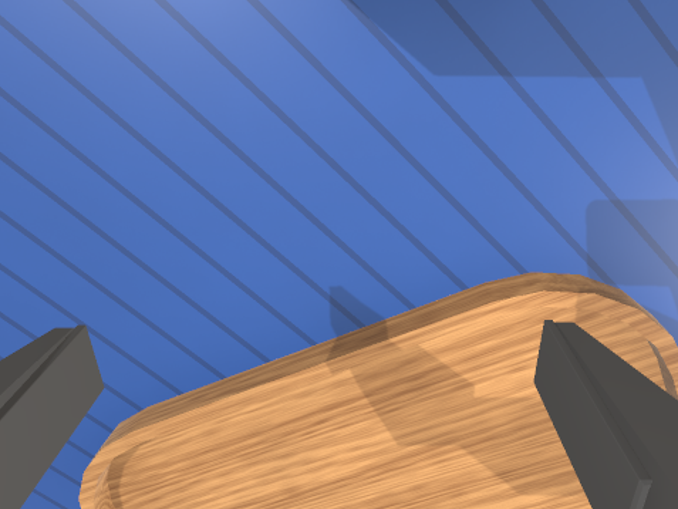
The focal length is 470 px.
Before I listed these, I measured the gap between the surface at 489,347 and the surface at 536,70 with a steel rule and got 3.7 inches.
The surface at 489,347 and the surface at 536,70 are 3.7 inches apart.
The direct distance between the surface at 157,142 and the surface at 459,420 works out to 5.7 inches.
